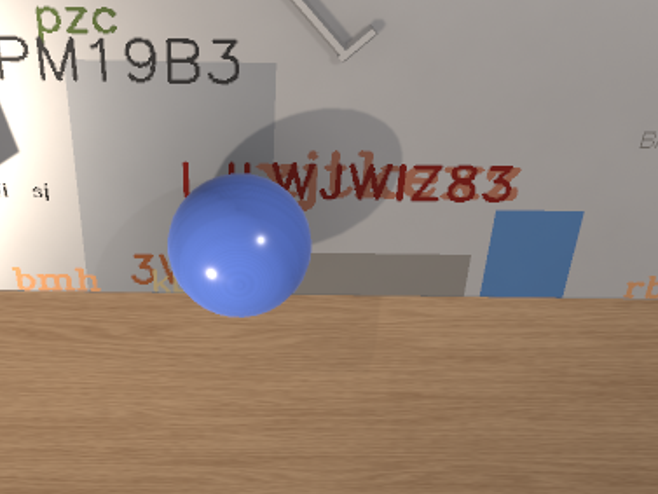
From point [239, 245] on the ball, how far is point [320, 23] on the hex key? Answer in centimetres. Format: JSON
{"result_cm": 10.2}

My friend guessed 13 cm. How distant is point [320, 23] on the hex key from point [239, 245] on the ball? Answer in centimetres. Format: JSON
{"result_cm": 10.2}

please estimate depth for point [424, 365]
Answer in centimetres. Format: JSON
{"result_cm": 147.9}

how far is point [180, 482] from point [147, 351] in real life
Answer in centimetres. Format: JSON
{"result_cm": 31.5}

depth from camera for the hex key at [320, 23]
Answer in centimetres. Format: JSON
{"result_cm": 37.5}

